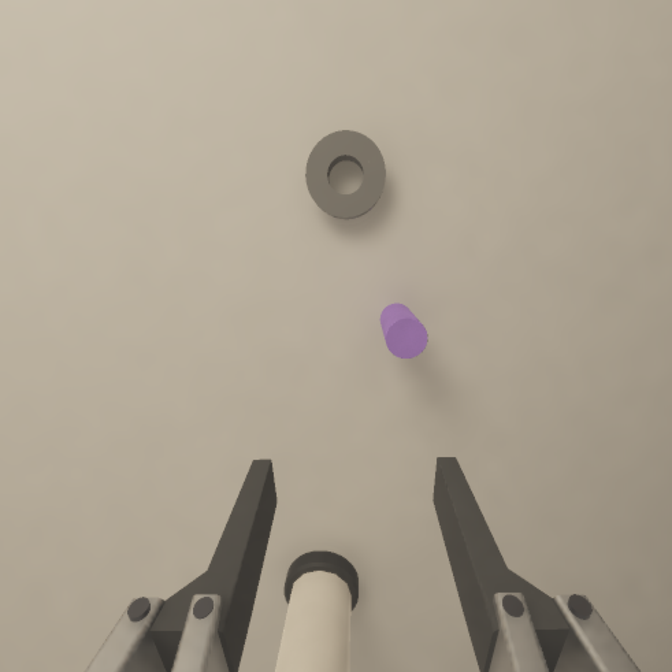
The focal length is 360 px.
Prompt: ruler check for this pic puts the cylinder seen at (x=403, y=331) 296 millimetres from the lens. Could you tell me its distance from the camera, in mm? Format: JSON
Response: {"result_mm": 296}

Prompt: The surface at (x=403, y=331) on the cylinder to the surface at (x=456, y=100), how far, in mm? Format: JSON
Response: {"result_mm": 230}

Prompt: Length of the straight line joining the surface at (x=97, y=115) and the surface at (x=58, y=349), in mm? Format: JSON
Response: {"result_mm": 257}

